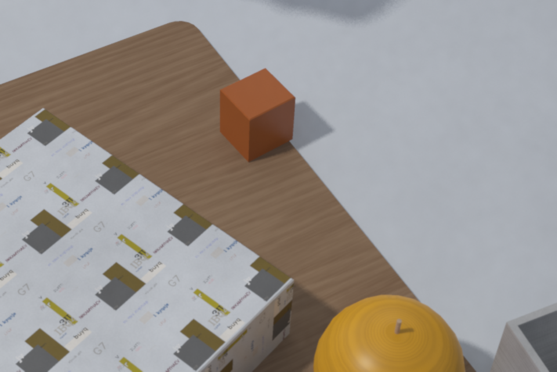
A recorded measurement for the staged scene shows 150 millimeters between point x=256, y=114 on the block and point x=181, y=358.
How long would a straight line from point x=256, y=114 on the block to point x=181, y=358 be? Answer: It's 150 millimeters.
